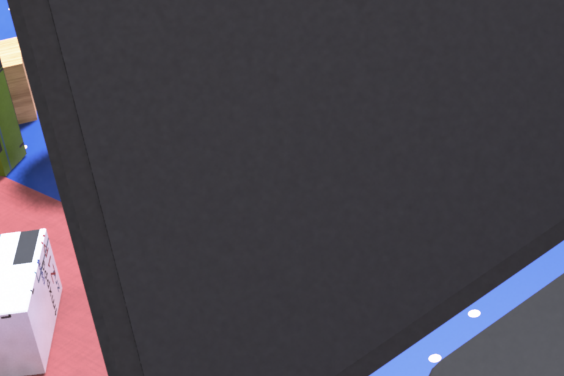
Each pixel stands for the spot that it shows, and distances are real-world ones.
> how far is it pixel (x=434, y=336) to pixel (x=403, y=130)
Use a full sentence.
Measured in 3D, the distance from pixel (x=434, y=336) to pixel (x=403, y=130) is 10.3 inches.
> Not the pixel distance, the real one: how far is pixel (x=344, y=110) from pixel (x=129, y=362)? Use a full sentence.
A string stretched from pixel (x=344, y=110) to pixel (x=129, y=362) would measure 4.6 inches.
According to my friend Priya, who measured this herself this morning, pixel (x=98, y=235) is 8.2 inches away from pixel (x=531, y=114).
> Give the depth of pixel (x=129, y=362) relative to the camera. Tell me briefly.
The scene depth at pixel (x=129, y=362) is 21.5 inches.
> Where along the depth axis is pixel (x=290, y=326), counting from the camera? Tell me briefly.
Measured from the camera, pixel (x=290, y=326) is 23.3 inches away.
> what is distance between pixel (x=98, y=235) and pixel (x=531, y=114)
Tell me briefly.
Pixel (x=98, y=235) and pixel (x=531, y=114) are 8.2 inches apart.
